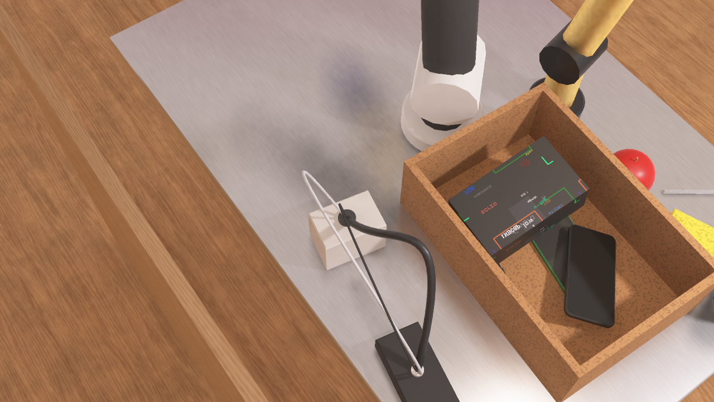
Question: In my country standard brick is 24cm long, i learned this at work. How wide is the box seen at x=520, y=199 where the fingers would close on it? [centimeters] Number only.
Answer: 11.5

